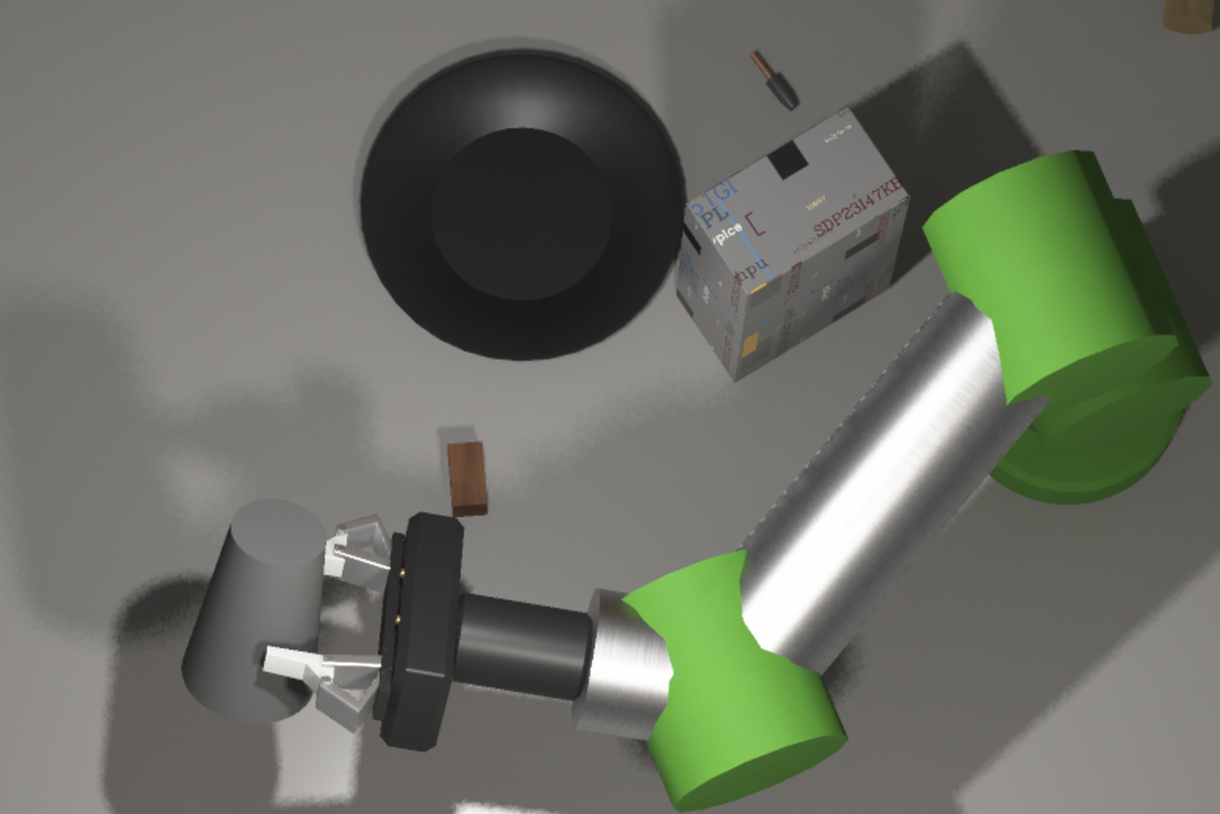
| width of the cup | 6cm |
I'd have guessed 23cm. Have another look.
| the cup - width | 6cm |
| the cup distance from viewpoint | 272cm |
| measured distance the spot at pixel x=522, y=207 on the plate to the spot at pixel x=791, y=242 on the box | 22cm |
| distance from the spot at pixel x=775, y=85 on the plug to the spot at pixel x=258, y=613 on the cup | 50cm |
